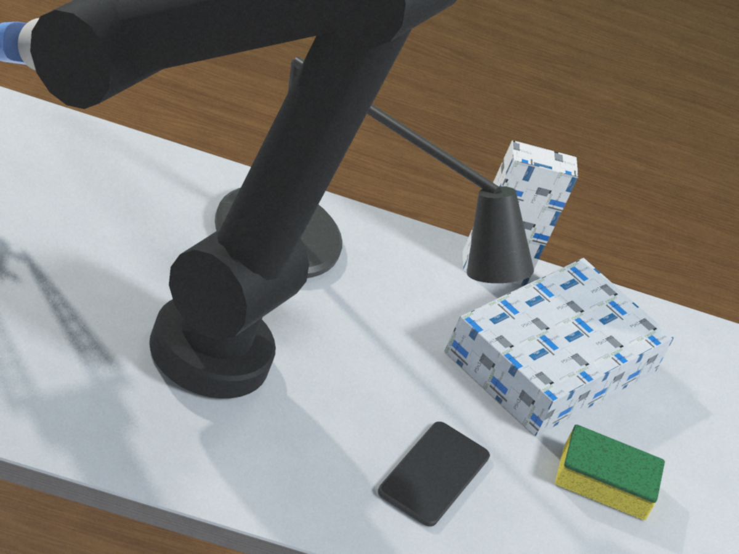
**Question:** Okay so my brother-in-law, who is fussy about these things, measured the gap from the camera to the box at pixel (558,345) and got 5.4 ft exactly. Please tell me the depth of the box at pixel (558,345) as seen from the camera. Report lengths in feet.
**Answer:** The answer is 5.4 ft.

